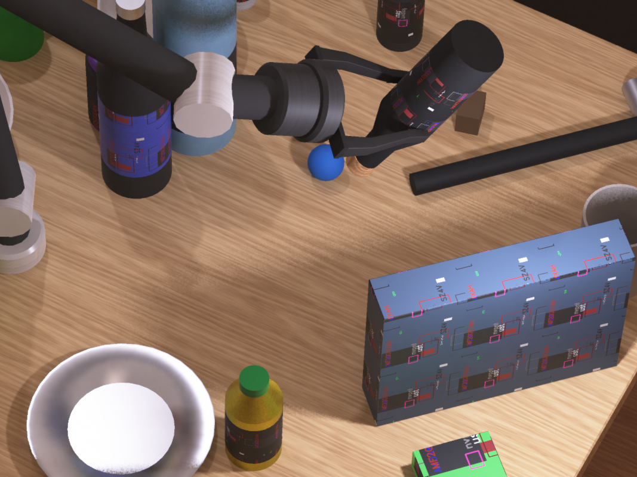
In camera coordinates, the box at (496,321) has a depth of 342 cm.
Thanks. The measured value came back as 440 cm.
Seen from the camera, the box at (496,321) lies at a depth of 440 cm.
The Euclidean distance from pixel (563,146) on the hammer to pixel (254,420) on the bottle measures 66 cm.
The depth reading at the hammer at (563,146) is 475 cm.
